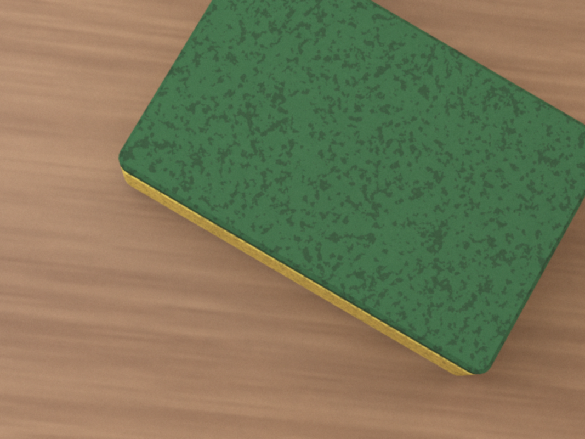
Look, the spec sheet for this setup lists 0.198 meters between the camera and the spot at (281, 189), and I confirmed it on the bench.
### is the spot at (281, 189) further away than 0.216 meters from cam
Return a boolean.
false

